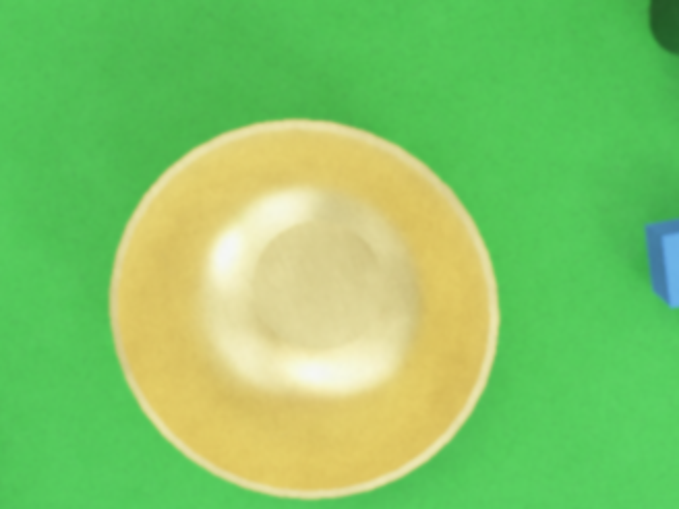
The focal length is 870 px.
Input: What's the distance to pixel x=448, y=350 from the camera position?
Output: approx. 0.395 m
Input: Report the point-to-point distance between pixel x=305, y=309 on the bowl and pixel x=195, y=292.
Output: approx. 0.053 m
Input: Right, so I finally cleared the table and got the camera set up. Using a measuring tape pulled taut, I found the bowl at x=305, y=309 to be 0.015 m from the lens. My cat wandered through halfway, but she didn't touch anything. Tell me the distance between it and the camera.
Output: I think there's been a mix-up: it looks like 0.424 m, not 0.015 m.
